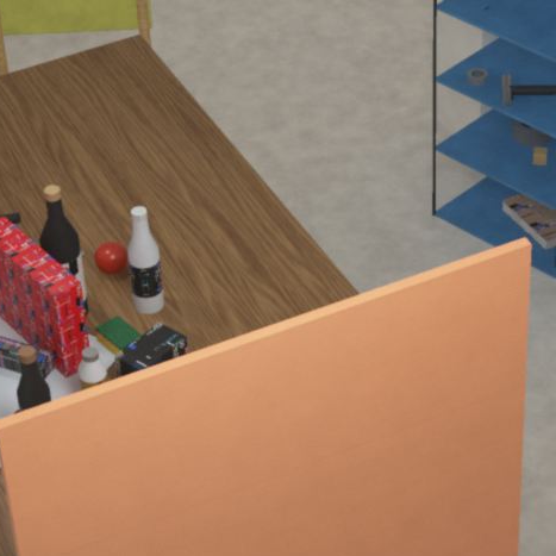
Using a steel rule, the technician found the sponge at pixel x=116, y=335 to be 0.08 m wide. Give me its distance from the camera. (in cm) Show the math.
Real span = 8.0 cm (your figure)
Opposite edges: (102, 344), (128, 324)
Span in pixels = √((128 - 102)² + (344 - 324)²) = 33 px
Focal length ≈ 2030 px
Depth = focal length × real span / span in pixels = 2030 × 8.0 / 33 = 492.1 cm
